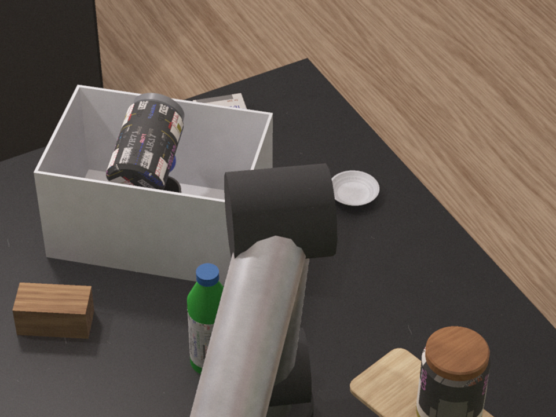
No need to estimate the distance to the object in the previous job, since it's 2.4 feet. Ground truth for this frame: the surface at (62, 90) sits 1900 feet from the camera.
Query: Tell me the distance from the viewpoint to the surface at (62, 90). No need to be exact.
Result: About 11 feet, going by the photo. Is 1900 feet a typo?
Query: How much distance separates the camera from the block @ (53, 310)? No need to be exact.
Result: 7 feet
